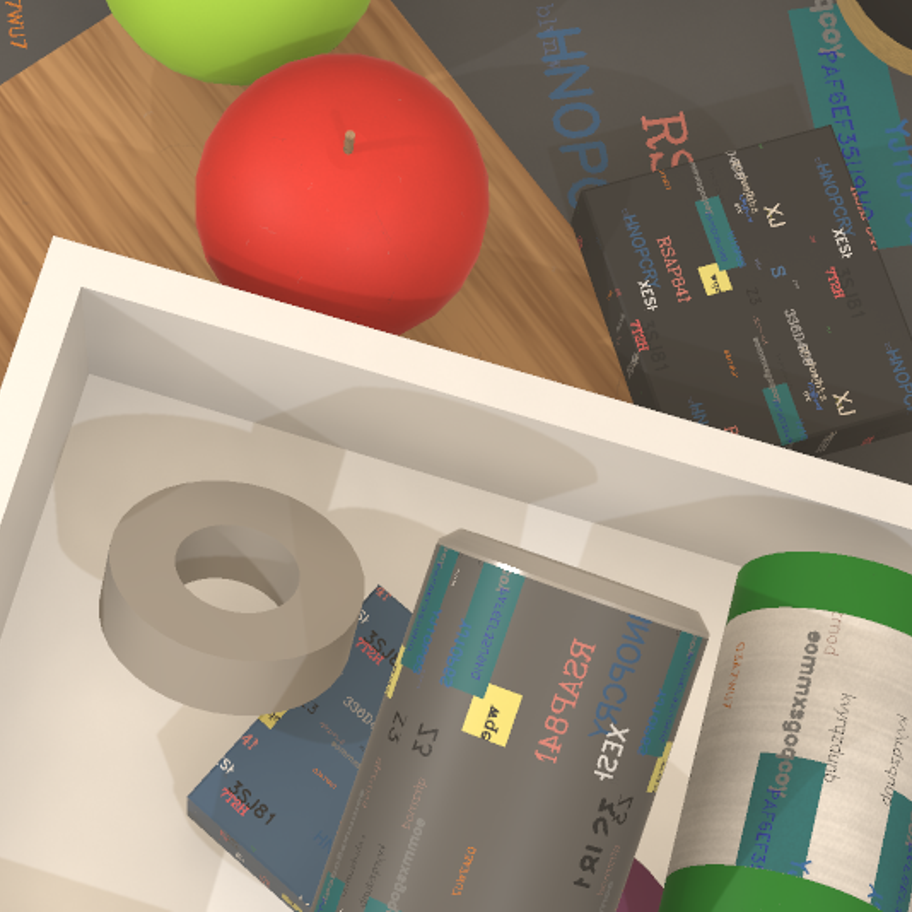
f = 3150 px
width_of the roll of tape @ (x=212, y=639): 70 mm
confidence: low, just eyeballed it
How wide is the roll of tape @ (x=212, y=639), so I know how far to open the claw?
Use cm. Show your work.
Depth ≈ 78.6 cm
Endpoints: (106, 566), (354, 629)
Size in pixels = √((354 - 106)² + (629 - 566)²) = 256 px
Actual size = depth · size in pixels / focal length = 78.6 · 256 / 3150 = 6.4 cm
